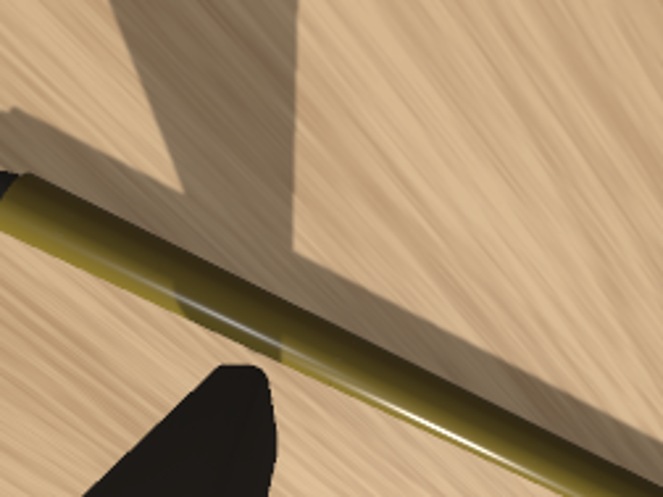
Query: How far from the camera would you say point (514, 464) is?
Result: The z-distance from the camera to point (514, 464) is 95 mm.
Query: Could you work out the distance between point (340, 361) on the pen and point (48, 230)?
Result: Measured in 3D, the distance from point (340, 361) on the pen to point (48, 230) is 38 mm.
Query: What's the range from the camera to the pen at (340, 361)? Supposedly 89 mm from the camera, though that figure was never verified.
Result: The range from the camera to the pen at (340, 361) is 92 mm.
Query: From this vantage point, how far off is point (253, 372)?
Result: The distance between the lens and point (253, 372) is 92 mm.
